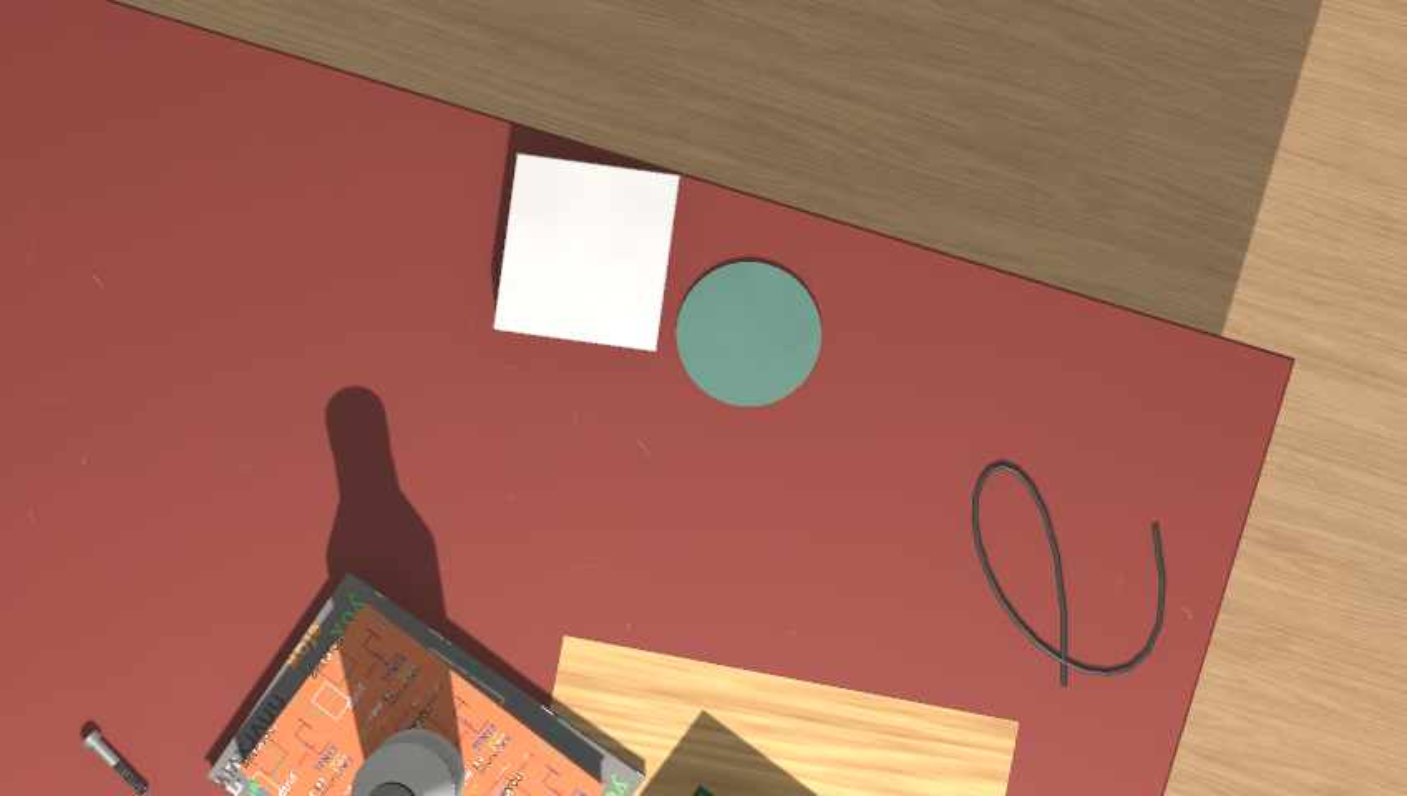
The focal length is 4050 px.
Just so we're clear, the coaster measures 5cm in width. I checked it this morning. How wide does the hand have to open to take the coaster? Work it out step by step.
True size = 5.0 cm (given)
There's nothing to calculate: the width is 5.0 cm.
